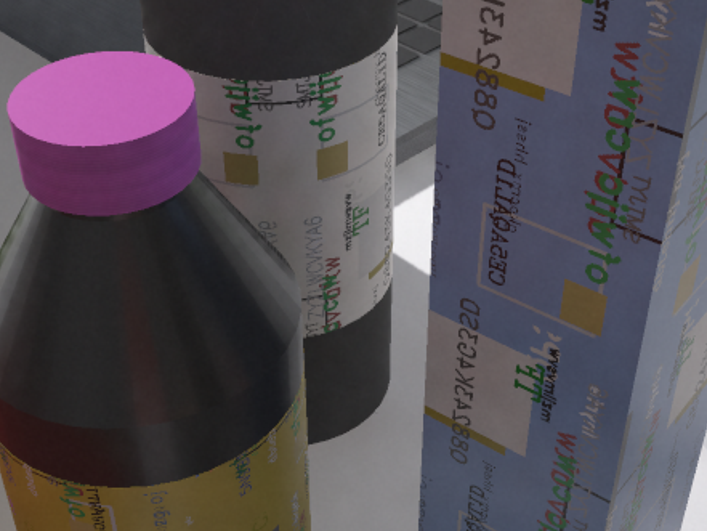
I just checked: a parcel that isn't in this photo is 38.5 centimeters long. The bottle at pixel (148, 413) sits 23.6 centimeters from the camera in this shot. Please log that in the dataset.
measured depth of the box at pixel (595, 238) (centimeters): 20
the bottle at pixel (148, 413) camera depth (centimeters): 23.6
